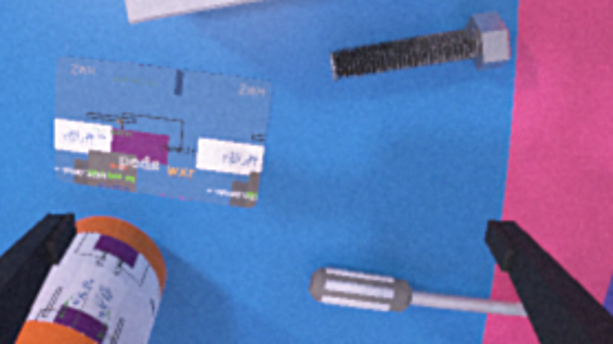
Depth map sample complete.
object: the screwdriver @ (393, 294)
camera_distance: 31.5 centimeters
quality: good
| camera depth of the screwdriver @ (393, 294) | 31.5 centimeters |
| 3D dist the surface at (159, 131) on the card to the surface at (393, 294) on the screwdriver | 16 centimeters |
